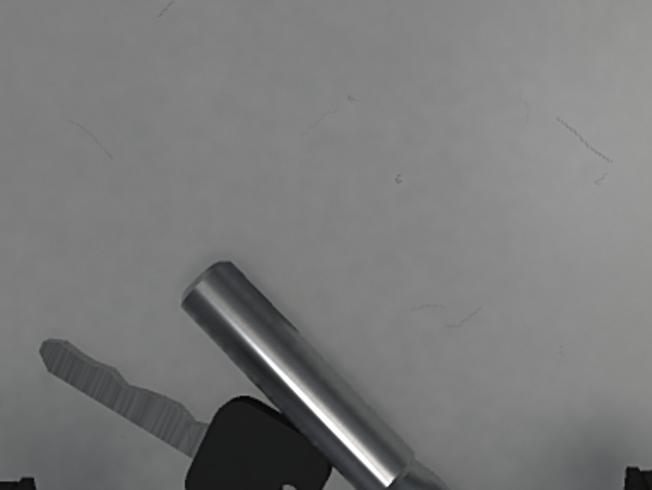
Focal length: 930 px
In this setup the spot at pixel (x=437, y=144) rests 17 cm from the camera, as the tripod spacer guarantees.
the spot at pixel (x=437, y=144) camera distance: 17 cm.
